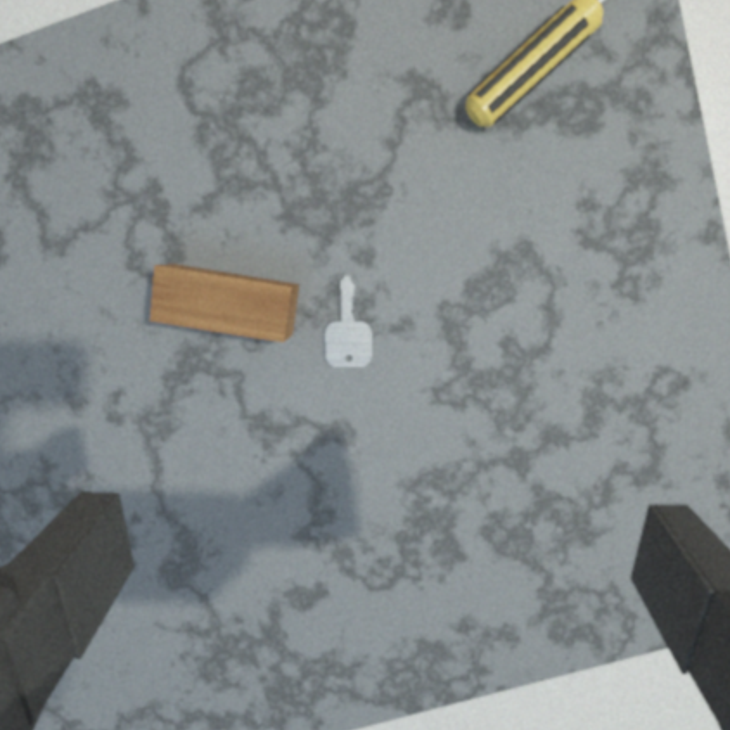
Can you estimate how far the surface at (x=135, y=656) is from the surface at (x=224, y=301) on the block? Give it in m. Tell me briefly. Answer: Roughly 0.221 m.
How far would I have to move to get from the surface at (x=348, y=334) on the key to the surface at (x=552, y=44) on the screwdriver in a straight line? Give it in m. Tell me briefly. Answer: It's about 0.159 m.
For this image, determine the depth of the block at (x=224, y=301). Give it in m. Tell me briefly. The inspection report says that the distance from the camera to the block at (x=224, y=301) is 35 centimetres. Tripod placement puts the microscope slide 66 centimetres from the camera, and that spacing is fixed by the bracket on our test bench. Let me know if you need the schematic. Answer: It's 0.35 m, as stated.
